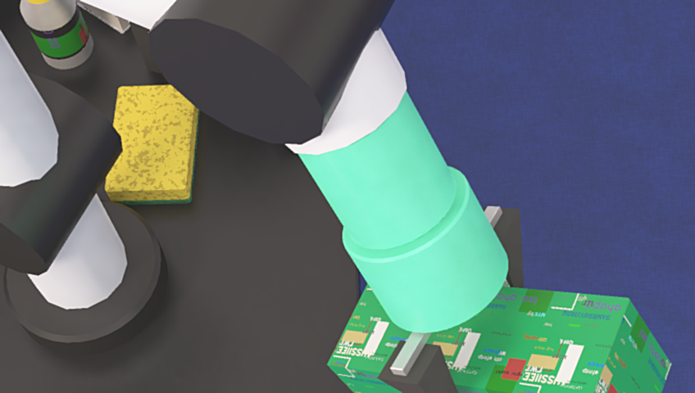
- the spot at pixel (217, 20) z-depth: 60.3 cm.
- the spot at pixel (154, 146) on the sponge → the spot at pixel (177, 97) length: 5.2 cm.
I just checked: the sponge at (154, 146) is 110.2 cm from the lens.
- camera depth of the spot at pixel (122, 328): 101.9 cm.
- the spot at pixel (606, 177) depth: 186.1 cm.
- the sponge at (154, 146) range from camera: 110.2 cm.
